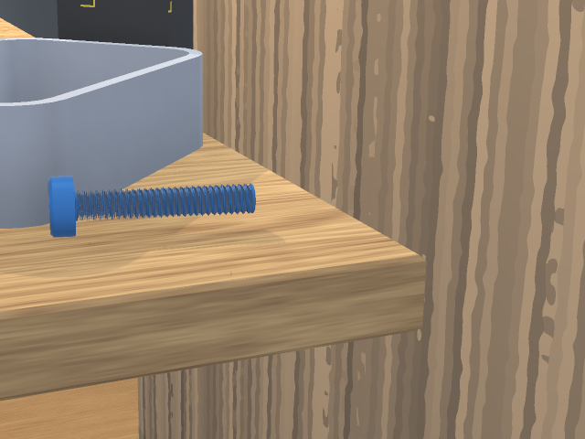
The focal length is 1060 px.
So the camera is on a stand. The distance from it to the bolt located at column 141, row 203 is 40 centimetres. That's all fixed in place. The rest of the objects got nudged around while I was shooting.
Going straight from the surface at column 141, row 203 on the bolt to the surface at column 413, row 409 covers 42 centimetres.
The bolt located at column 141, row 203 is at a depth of 40 centimetres.
